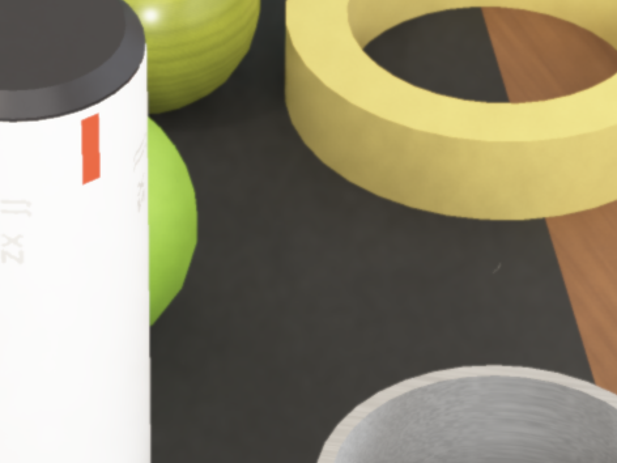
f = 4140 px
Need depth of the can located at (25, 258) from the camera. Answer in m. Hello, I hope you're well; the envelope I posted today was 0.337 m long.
Around 0.851 m
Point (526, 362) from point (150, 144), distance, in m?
Around 0.104 m
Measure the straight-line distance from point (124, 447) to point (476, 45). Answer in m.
Around 0.218 m
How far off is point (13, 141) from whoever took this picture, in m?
Around 0.832 m
